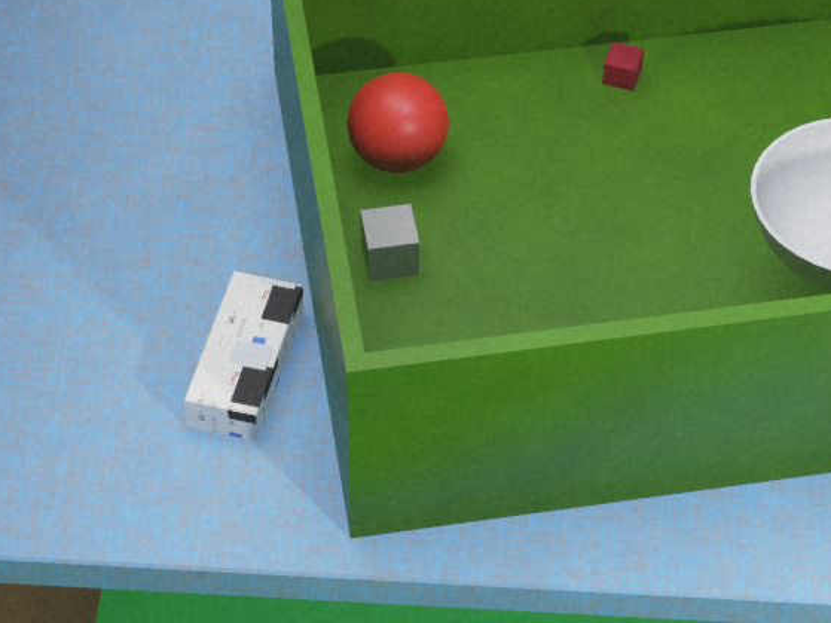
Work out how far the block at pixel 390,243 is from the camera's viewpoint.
I'd estimate 1.59 m.
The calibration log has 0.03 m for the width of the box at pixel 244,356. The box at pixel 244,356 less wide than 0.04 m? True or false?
True
